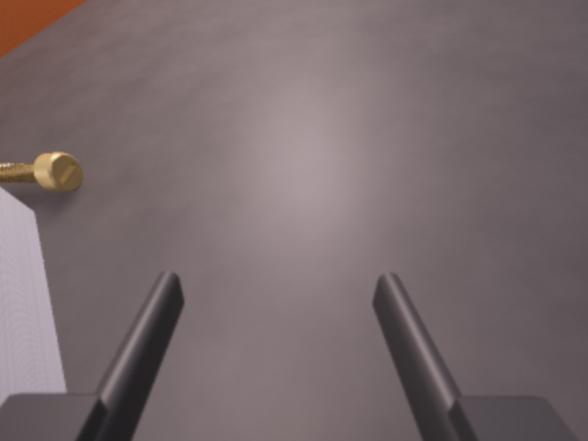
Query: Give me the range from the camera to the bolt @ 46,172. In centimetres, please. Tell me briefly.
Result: Looks like 21.5 centimeters.
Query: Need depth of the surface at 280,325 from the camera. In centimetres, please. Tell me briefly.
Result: 14.8 centimeters.
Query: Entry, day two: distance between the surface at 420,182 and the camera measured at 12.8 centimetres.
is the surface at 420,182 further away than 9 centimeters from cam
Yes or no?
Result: Yes
